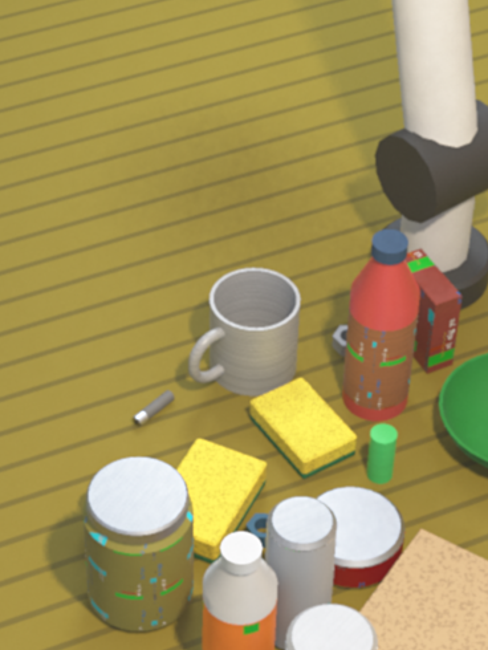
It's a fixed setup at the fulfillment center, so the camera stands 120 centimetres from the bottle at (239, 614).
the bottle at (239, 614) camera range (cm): 120
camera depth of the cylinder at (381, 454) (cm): 136
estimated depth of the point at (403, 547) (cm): 134
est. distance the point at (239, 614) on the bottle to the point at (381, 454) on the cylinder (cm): 21
